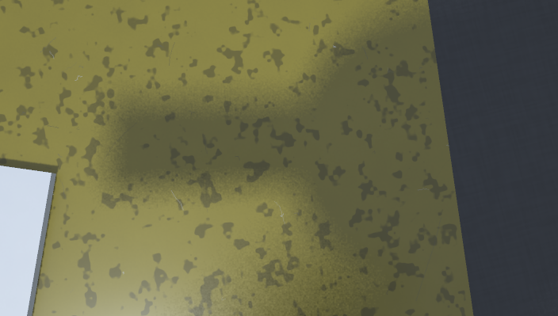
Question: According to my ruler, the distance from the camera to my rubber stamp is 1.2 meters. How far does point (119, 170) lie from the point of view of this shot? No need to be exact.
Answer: 0.25 meters.

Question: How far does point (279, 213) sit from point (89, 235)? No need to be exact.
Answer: 0.07 meters.

